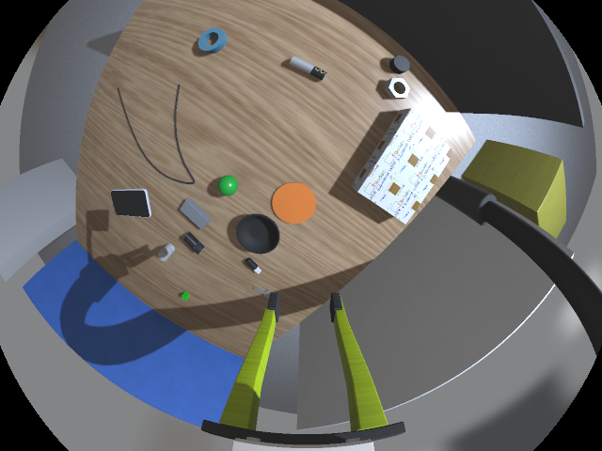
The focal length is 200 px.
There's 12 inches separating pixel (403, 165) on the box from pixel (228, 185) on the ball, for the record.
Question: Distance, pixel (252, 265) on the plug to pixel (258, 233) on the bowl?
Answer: Around 3.1 inches.

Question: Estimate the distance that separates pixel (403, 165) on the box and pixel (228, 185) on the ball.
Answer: 12 inches.

